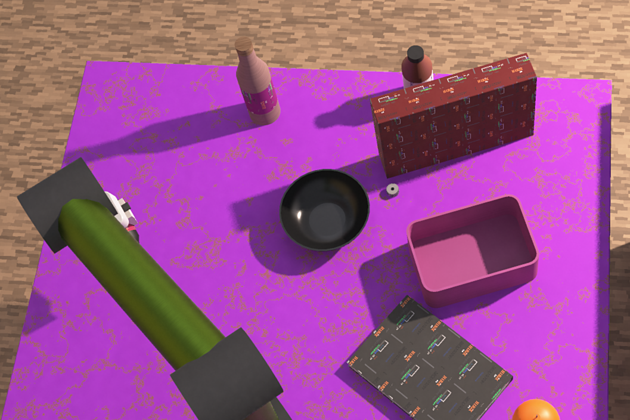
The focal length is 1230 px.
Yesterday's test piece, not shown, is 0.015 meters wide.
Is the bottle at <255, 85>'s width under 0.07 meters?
Yes.

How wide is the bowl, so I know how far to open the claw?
About 0.16 meters.

